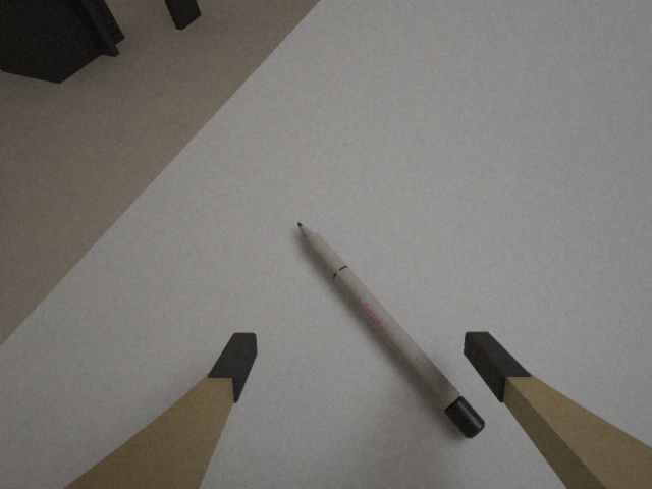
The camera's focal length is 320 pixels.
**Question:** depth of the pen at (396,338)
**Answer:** About 13.1 cm.

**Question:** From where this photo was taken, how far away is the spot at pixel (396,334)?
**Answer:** About 13.1 cm.

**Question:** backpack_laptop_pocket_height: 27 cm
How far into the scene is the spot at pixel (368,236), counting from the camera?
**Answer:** About 17 cm.

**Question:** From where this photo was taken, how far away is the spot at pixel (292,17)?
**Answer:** About 186.5 cm.

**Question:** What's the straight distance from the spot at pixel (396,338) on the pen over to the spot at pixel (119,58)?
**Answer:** About 223.8 cm.

